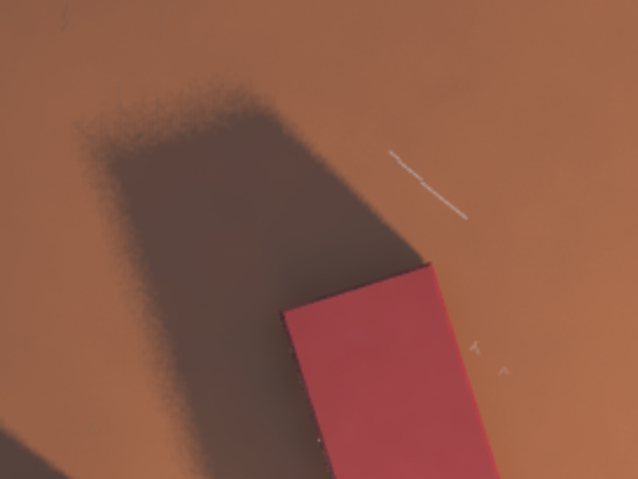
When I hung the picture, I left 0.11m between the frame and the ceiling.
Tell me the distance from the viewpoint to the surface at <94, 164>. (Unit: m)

2.09m from the camera.

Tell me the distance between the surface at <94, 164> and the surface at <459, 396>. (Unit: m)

Somewhere around 0.14m.

